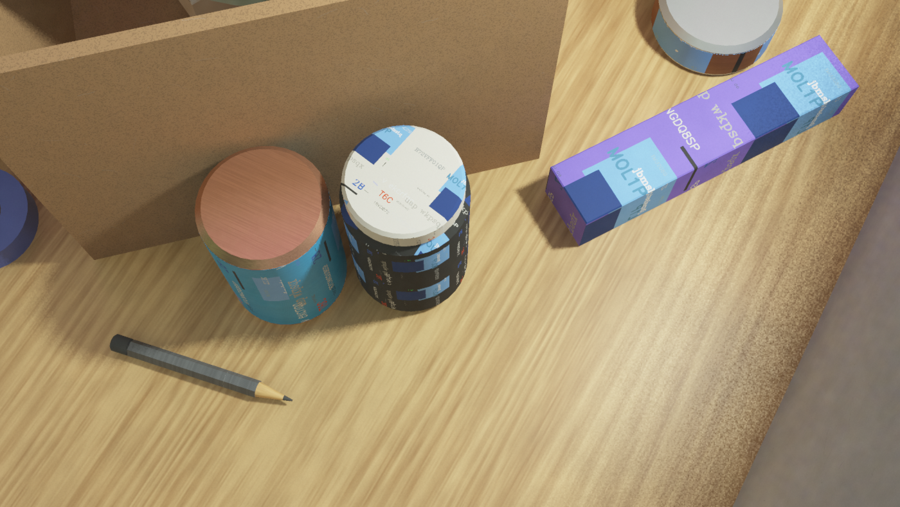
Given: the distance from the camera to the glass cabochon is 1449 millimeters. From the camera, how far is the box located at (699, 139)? 651 millimeters
